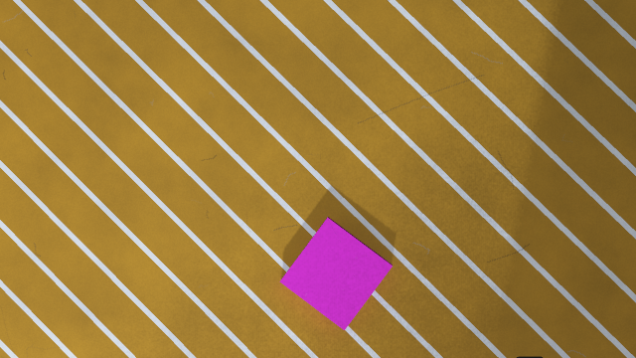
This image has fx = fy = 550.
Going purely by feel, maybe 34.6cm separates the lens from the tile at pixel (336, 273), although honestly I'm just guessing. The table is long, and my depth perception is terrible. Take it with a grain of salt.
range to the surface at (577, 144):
30.8cm
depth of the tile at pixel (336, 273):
30.8cm
